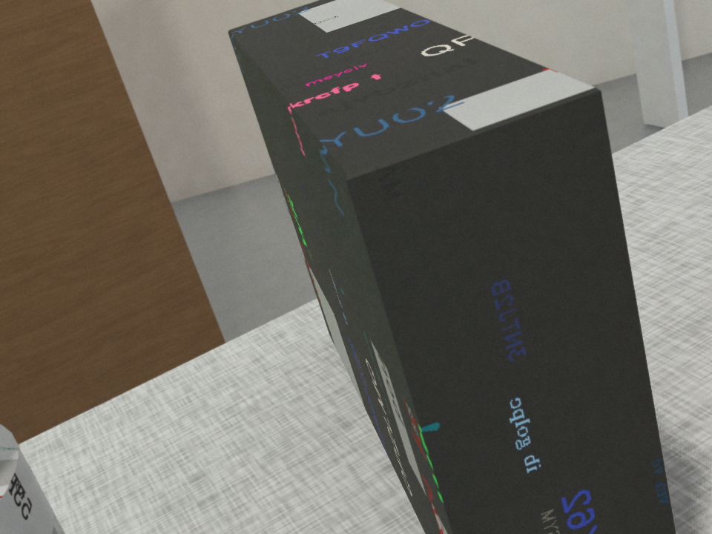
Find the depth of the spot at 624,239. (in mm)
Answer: 210 millimeters
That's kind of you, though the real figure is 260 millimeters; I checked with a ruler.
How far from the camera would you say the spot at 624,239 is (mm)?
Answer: 260 millimeters
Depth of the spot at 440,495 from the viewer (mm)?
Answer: 278 millimeters
